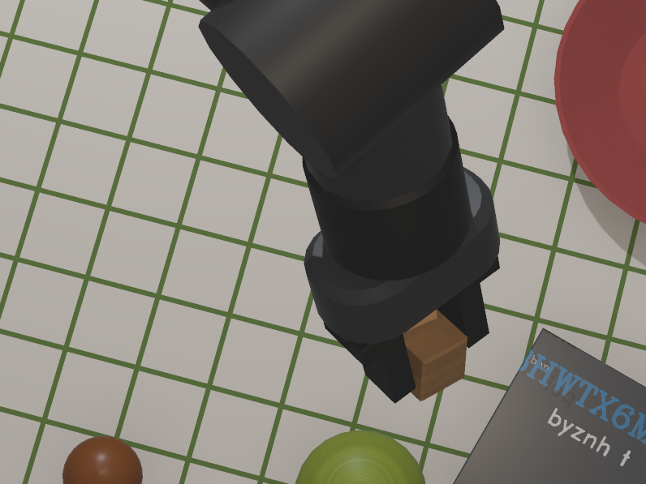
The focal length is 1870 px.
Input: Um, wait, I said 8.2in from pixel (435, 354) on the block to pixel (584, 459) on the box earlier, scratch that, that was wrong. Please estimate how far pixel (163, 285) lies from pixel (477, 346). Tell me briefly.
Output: Straight-line distance, pixel (163, 285) to pixel (477, 346): 7.1in.
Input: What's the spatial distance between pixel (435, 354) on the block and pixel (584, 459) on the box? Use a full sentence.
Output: The vector from pixel (435, 354) on the block to pixel (584, 459) on the box has a length of 6in.
